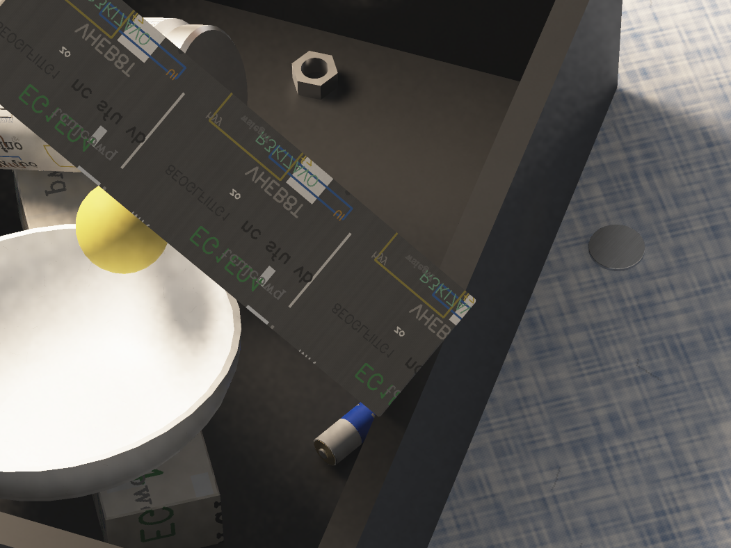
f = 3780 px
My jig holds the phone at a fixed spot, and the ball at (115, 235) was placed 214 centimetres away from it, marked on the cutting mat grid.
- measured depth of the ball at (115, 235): 214 centimetres
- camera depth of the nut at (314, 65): 240 centimetres
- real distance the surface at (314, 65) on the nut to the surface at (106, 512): 39 centimetres
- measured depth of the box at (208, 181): 191 centimetres
